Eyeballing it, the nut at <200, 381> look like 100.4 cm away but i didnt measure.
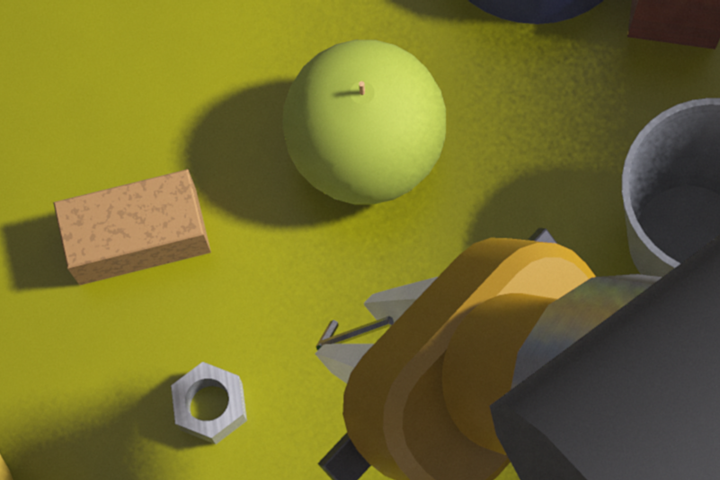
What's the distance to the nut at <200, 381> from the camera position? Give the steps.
Real size ≈ 3.6 cm
Edge pixels: (178, 426), (239, 380)
Size in the image = √((239 - 178)² + (426 - 380)²) = 76 px
Focal length ≈ 1580 px
Distance from the camera = focal length × real size / size in the image = 1580 × 3.6 / 76 = 74.8 cm
